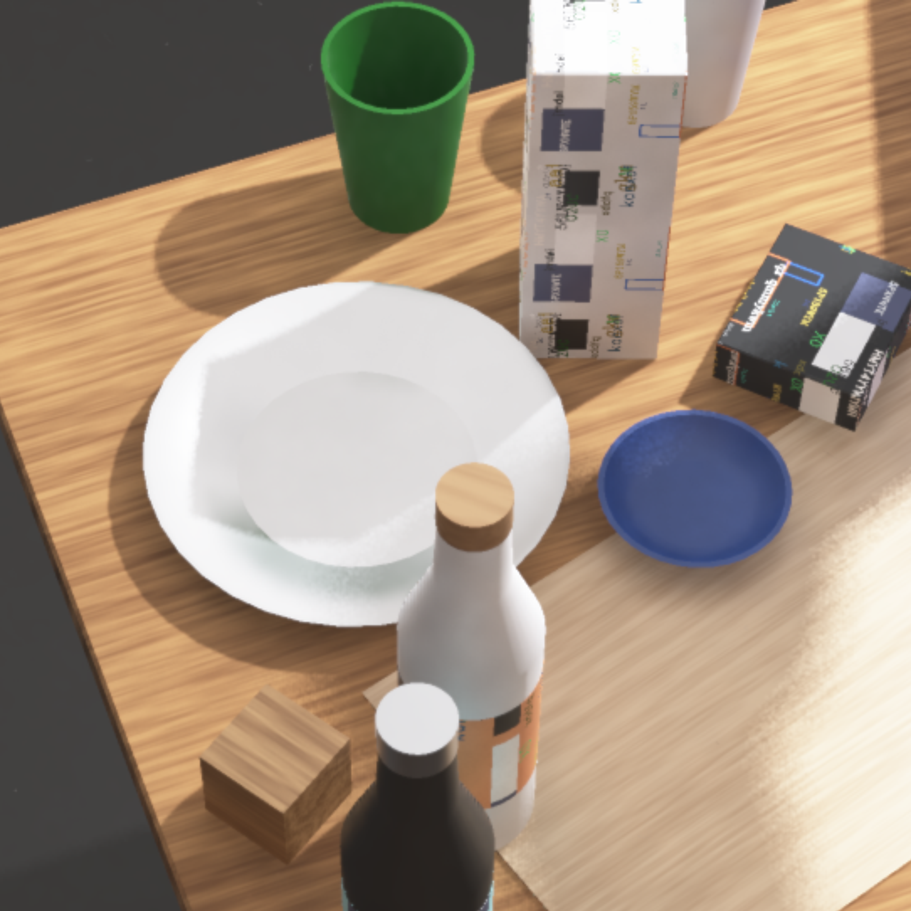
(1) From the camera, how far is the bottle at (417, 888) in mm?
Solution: About 1111 mm
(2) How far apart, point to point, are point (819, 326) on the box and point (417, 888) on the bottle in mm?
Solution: About 431 mm
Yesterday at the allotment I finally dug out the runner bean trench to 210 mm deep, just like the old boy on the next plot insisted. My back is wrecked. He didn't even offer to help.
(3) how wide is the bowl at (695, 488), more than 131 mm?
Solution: Nope
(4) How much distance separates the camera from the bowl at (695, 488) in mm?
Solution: About 1389 mm
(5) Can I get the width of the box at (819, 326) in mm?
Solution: About 77 mm
